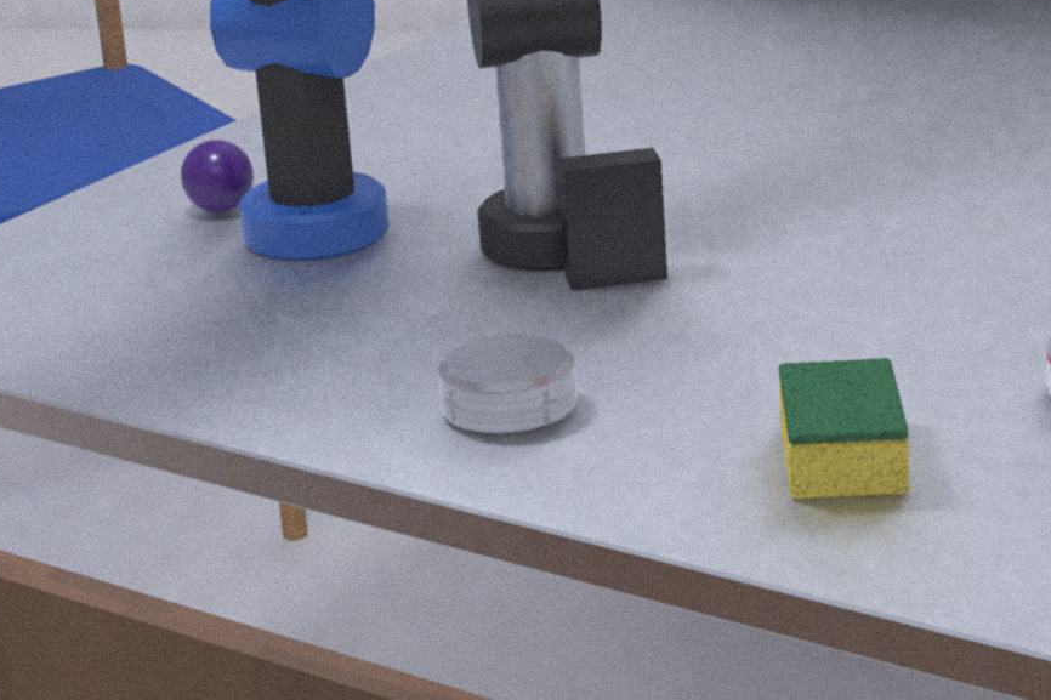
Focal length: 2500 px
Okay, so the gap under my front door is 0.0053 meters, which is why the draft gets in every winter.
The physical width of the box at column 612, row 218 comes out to 0.07 meters.
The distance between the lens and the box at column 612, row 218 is 1.73 meters.
